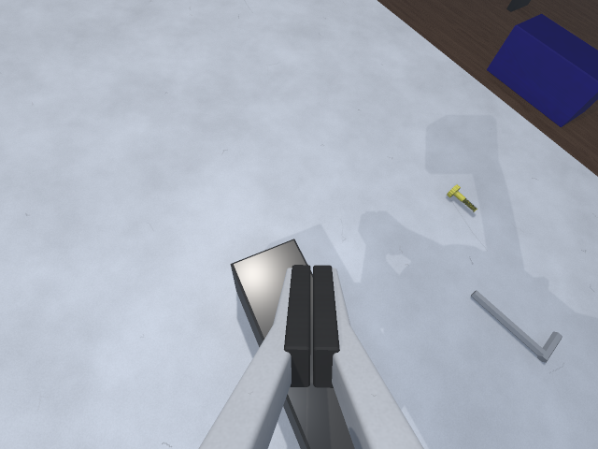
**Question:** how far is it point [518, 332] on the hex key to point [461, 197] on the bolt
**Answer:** 4.3 inches

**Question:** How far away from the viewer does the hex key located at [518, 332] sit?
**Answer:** 9.4 inches

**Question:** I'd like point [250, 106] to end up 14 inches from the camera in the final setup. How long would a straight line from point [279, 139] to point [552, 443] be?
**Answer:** 11.4 inches

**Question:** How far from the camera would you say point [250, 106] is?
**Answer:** 12.9 inches

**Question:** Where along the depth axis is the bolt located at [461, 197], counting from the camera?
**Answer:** 11.4 inches

